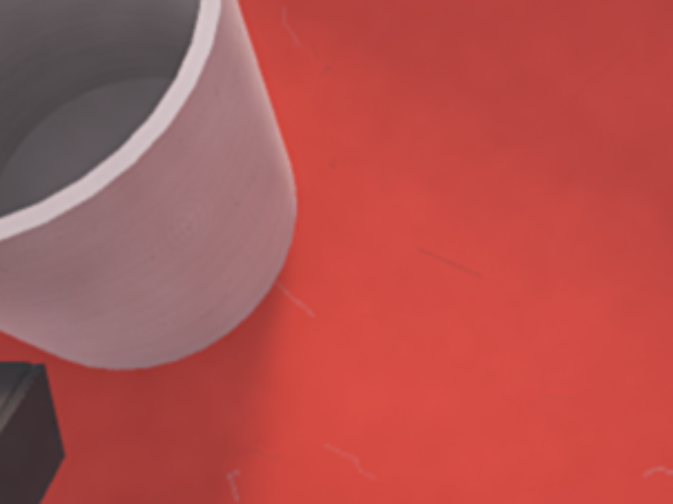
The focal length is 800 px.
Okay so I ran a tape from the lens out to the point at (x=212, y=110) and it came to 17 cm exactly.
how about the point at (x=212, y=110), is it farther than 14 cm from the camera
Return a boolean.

true

